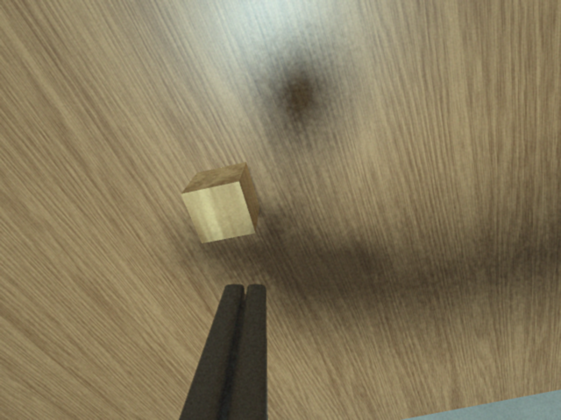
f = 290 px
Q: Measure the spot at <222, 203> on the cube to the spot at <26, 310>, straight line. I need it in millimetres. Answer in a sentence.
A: As the crow flies, the spot at <222, 203> on the cube to the spot at <26, 310> is 185 mm.
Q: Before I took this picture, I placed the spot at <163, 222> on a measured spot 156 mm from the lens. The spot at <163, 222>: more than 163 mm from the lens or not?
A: no
